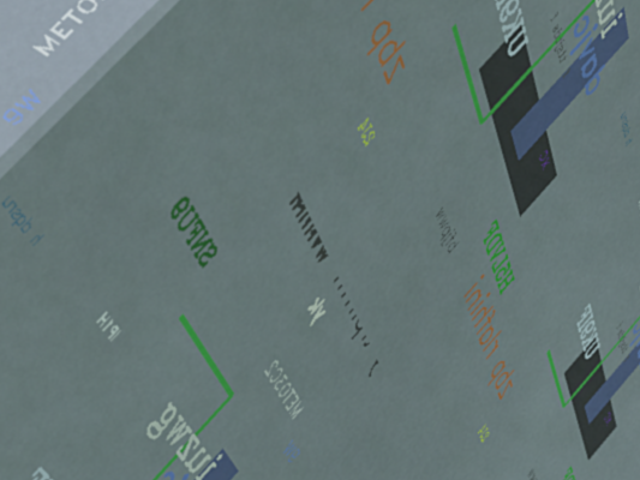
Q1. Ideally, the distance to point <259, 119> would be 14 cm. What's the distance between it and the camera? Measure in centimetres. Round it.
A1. 15 cm

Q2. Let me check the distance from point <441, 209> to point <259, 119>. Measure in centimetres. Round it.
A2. 4 cm

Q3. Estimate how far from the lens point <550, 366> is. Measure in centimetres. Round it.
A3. 22 cm

